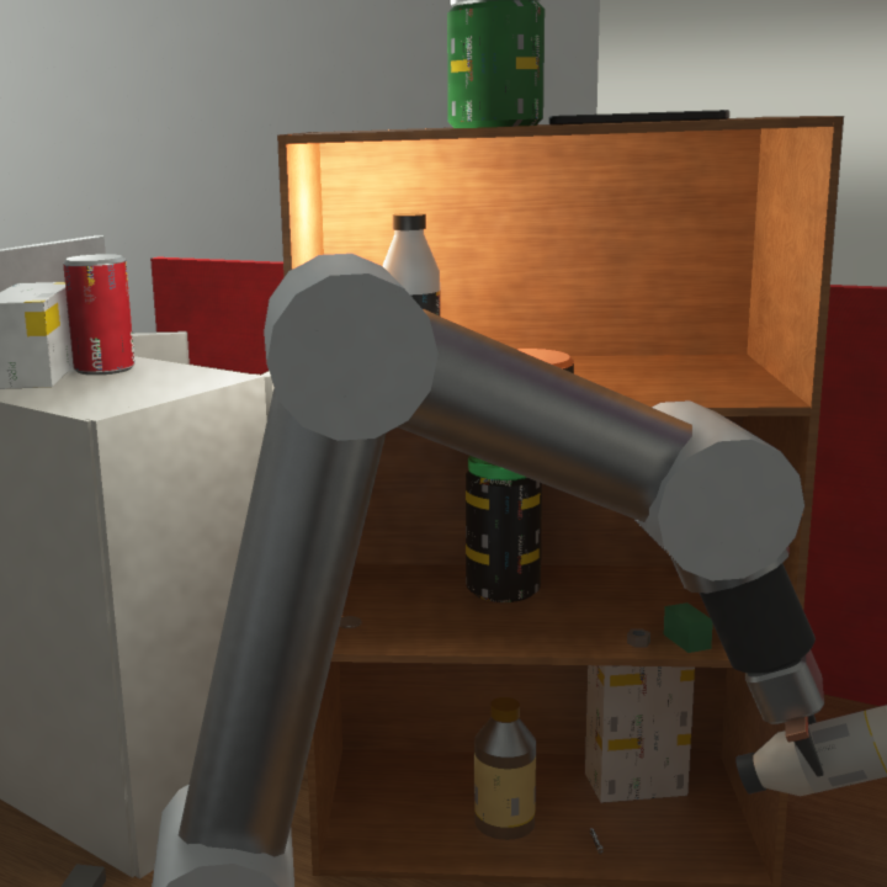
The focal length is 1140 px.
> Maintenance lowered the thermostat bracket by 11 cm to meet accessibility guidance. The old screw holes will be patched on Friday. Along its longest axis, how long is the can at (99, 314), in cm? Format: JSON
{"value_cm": 12.4}
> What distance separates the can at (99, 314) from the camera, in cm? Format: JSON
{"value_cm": 119.7}
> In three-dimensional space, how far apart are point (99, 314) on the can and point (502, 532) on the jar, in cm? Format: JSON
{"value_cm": 47.7}
